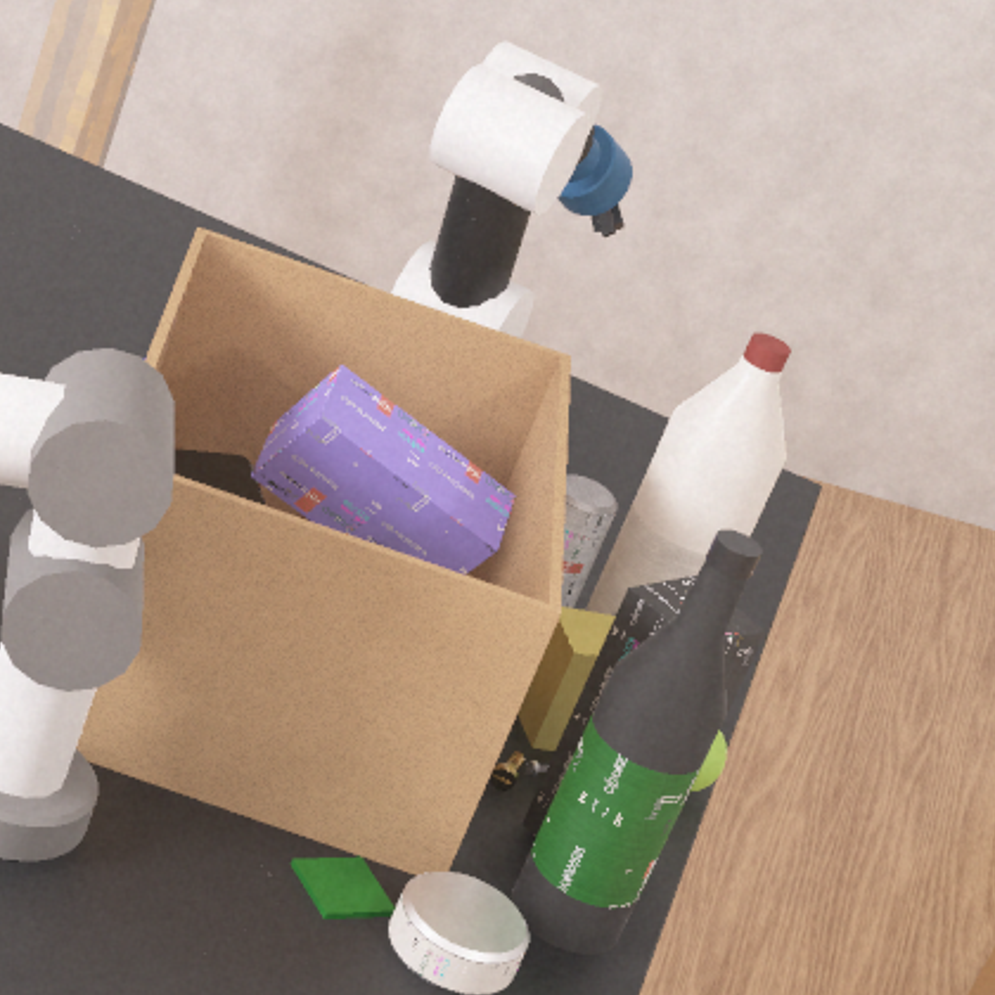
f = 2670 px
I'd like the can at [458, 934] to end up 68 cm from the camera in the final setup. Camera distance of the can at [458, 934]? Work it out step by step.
Real size: about 8.2 cm
Edges: (399, 903), (518, 963)
Size in pixels = sqrt((518 - 399)^2 + (963 - 903)^2) = 133 px
Distance = focal length * real size / size in pixels = 2670 * 8.2 / 133 = 164.6 cm
